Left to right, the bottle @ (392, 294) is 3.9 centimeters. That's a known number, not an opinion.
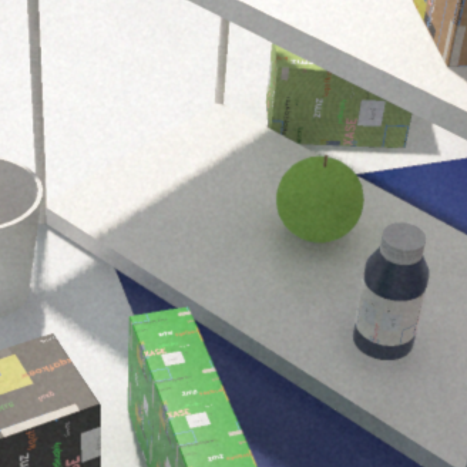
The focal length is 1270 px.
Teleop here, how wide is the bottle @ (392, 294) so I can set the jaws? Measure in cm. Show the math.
Physical size = 3.9 cm (given)
There's nothing to calculate: the width is 3.9 cm.
